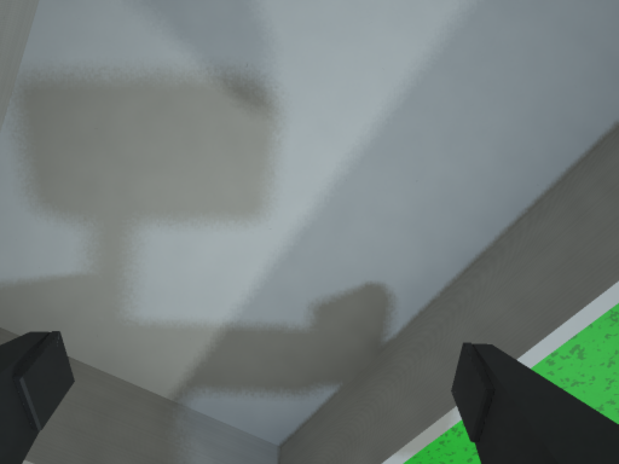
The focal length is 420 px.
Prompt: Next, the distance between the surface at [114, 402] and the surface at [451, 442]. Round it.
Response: 16 centimetres

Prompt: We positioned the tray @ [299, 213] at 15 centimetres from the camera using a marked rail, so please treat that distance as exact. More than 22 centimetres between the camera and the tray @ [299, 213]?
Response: Nope

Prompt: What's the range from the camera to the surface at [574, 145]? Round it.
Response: 14 centimetres

